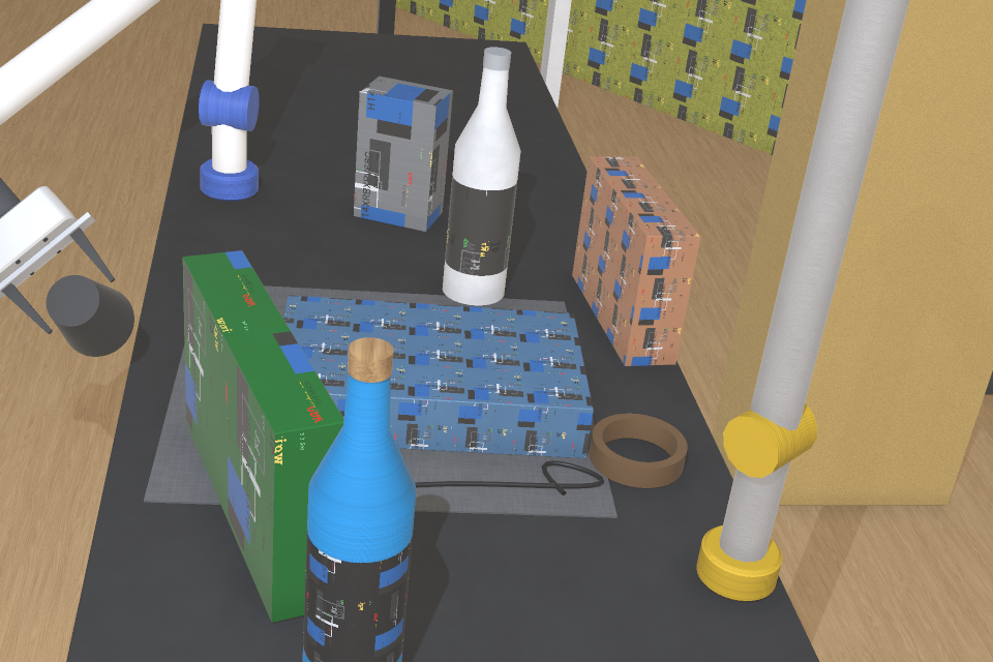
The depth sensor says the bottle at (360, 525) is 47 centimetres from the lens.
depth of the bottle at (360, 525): 47 centimetres.
